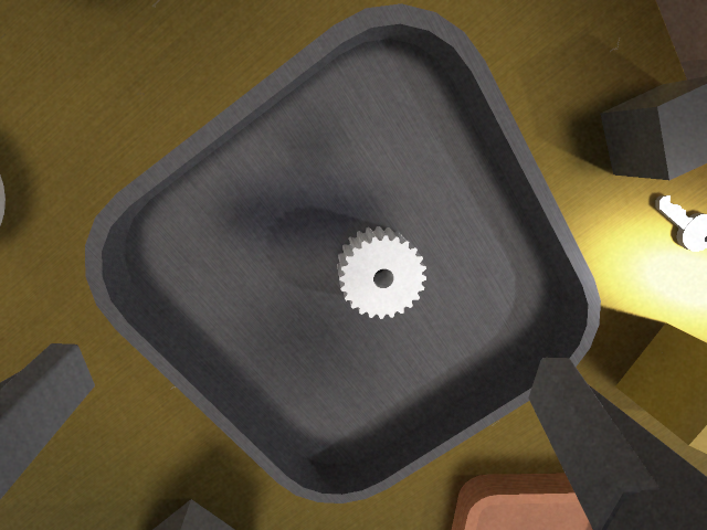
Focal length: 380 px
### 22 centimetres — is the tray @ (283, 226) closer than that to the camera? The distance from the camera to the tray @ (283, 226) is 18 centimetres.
Yes.

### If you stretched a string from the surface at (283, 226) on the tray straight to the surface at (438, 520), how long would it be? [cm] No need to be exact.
22 centimetres.

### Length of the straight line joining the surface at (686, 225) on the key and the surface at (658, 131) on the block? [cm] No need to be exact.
8 centimetres.

